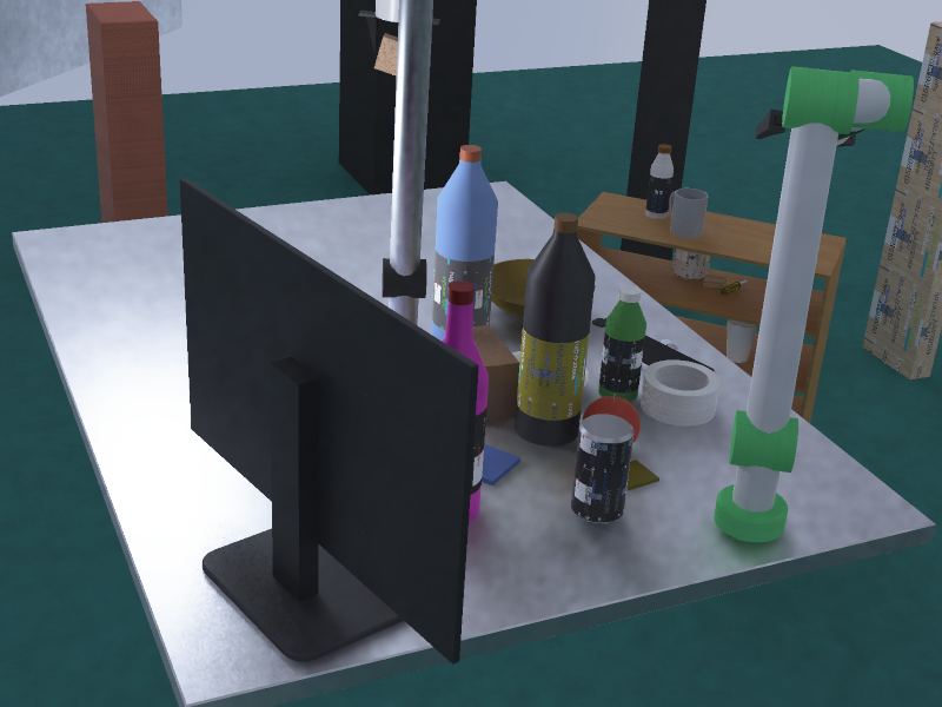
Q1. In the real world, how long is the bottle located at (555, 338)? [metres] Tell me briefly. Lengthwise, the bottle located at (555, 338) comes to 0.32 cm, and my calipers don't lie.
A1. 0.32 cm can't be right. It looks like about 0.32 meters.

